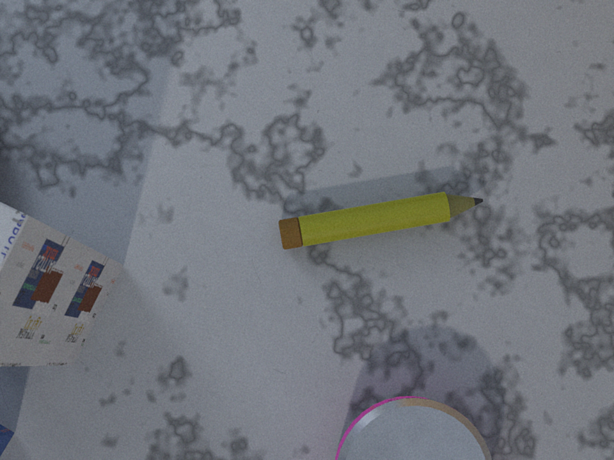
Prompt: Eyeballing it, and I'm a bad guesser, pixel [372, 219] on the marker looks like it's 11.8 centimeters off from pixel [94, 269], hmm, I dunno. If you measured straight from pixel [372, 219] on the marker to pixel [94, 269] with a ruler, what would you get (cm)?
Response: 15.6

